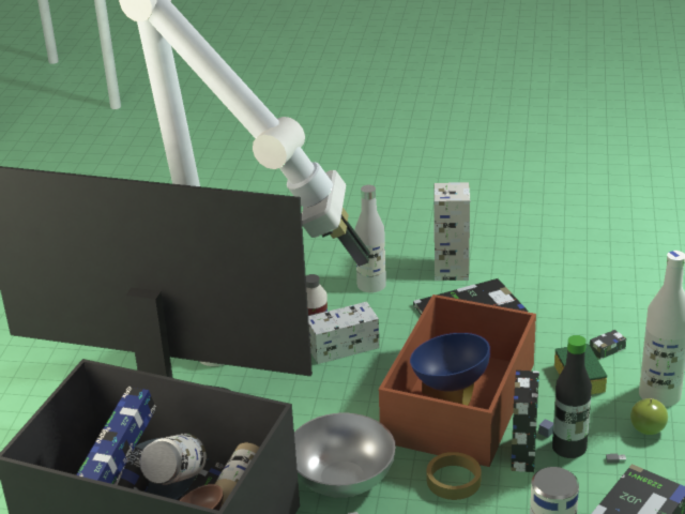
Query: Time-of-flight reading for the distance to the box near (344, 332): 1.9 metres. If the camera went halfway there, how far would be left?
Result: Going by the figure you gave, it's 0.95 metres.
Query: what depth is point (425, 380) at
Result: 1.73 metres.
